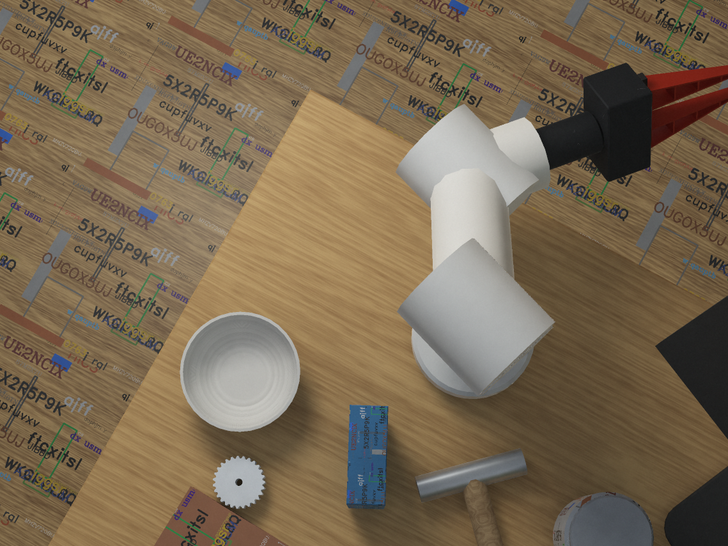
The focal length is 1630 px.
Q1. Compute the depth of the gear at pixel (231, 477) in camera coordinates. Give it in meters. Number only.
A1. 1.63

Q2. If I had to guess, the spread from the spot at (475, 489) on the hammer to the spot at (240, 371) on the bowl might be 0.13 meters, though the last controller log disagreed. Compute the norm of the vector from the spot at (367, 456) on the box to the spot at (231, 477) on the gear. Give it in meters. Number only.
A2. 0.2

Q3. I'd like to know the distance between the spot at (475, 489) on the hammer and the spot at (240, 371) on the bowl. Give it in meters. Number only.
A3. 0.27

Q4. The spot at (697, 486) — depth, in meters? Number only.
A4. 1.65

